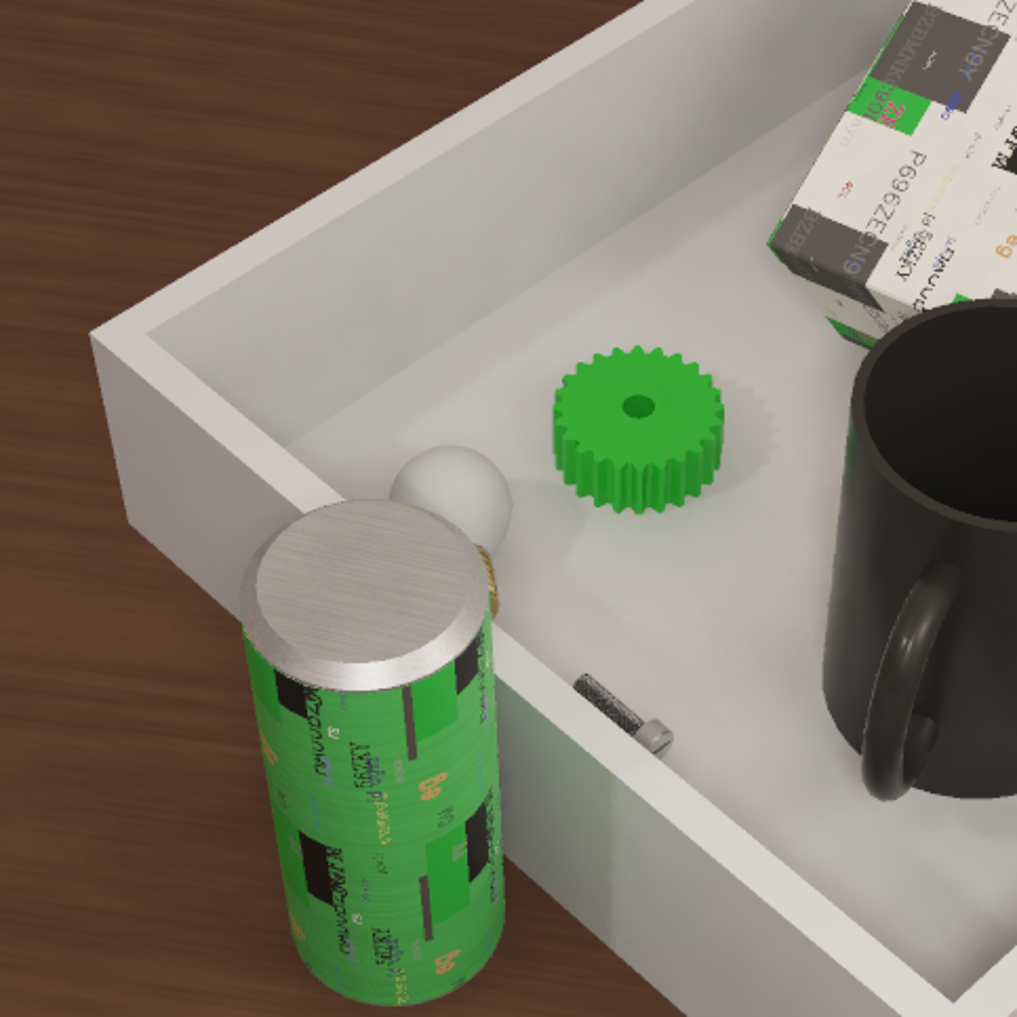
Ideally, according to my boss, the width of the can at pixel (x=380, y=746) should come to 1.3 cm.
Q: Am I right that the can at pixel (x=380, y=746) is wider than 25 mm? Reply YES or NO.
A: YES
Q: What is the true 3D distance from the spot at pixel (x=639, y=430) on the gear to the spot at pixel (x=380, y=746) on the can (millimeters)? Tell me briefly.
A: Estimated: 205 mm.
